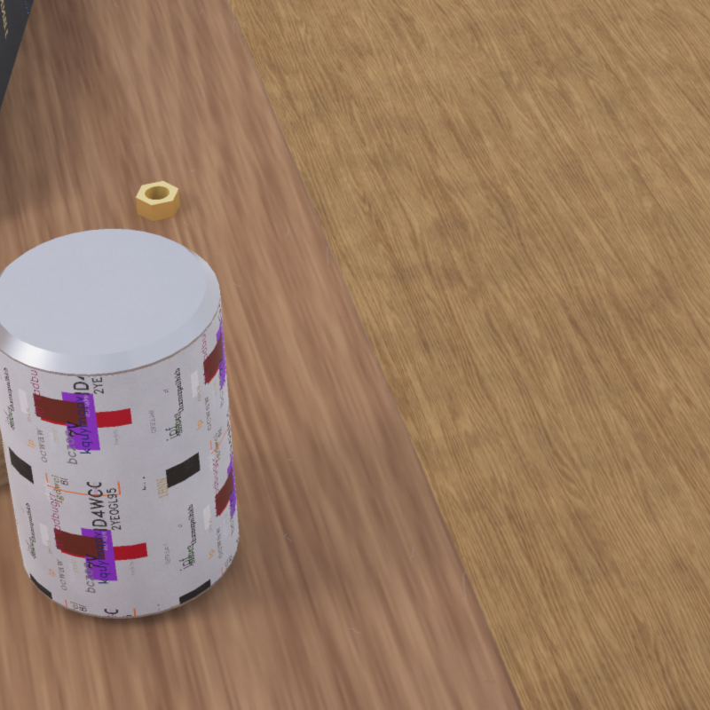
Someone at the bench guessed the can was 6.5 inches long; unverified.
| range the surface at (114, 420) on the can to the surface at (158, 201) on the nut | 9.9 inches |
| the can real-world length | 5 inches |
